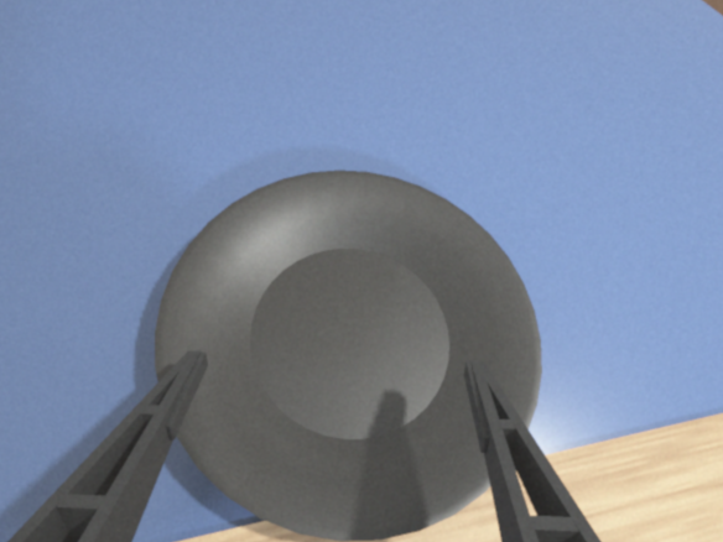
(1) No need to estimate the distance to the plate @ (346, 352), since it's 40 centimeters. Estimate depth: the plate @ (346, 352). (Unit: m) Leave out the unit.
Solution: 0.4
